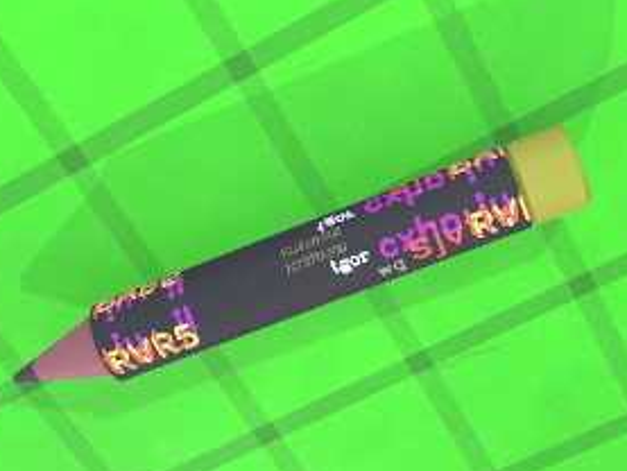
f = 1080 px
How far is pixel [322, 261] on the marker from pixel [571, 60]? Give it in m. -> 0.059 meters
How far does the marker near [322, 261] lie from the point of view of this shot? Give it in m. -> 0.2 meters
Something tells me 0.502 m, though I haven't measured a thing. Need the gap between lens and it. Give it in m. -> 0.2 meters
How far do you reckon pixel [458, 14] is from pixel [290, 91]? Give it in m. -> 0.034 meters
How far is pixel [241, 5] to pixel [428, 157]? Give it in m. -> 0.046 meters
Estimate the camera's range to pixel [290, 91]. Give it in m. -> 0.202 meters
